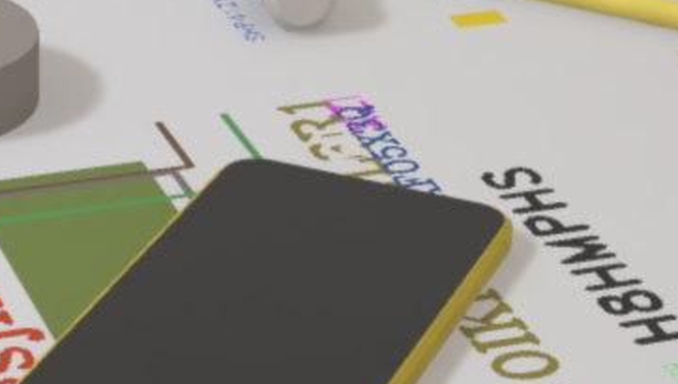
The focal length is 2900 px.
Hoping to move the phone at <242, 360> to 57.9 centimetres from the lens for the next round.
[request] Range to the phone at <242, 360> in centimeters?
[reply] Around 62.3 centimetres.
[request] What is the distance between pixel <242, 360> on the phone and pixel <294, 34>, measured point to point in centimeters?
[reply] Around 19.2 centimetres.
